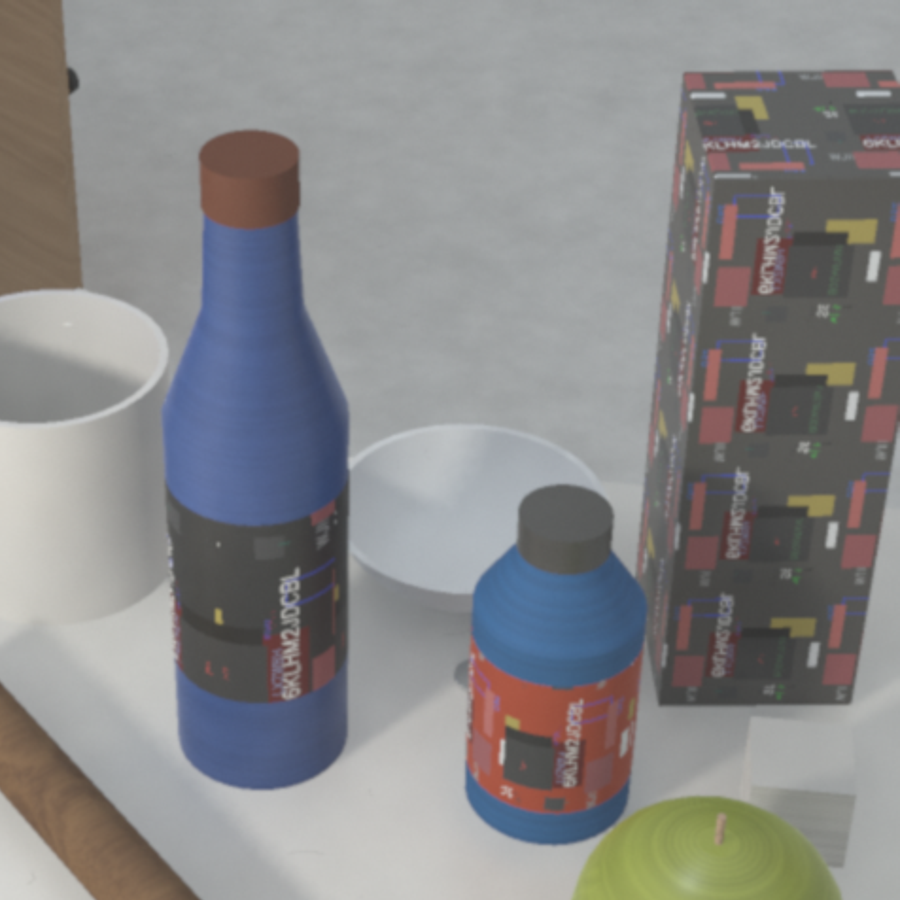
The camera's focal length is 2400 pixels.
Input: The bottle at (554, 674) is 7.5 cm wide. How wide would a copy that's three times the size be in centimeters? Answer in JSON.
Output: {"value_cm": 22.5}
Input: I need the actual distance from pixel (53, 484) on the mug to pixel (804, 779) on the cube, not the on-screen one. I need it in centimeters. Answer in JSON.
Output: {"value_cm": 38}
